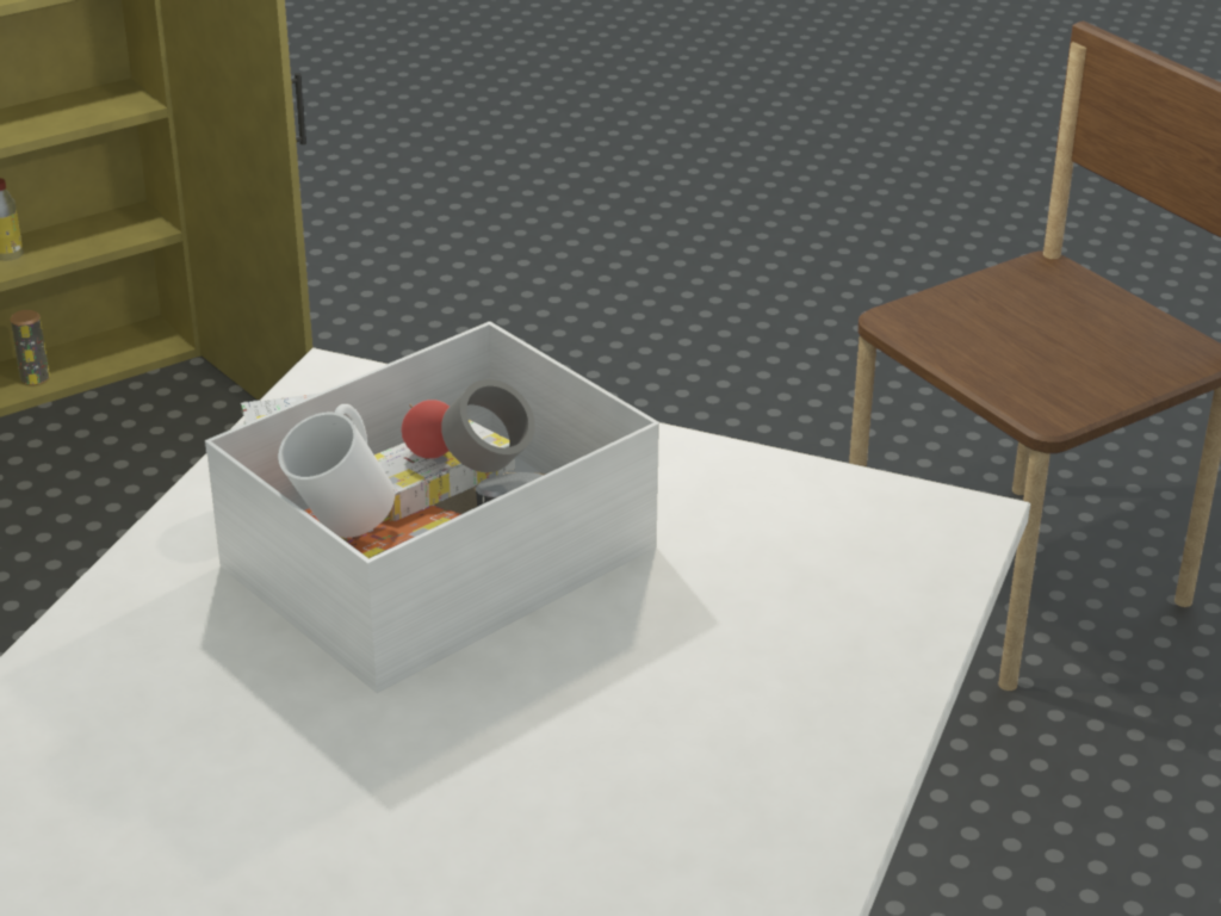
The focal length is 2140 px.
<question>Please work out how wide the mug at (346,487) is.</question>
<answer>9 centimeters</answer>
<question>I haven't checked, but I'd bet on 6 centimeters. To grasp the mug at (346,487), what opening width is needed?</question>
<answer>9 centimeters</answer>
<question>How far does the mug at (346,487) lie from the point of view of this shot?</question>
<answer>226 centimeters</answer>
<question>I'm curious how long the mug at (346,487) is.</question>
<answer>14 centimeters</answer>
